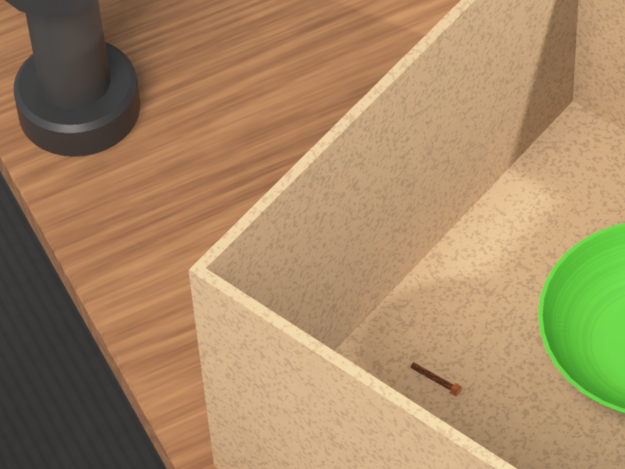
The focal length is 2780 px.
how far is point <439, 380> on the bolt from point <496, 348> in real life Just about 0.05 metres.
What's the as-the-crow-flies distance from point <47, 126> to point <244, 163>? It's about 0.14 metres.
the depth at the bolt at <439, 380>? Estimated at 1.85 metres.
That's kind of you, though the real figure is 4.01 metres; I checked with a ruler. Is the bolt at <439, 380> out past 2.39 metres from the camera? yep
